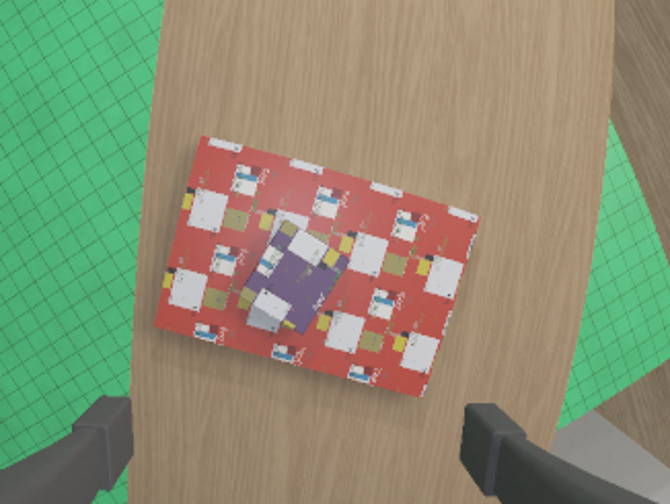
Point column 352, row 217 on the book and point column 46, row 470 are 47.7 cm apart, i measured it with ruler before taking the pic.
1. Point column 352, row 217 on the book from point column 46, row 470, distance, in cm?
47.7
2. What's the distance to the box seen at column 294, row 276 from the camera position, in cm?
54.2
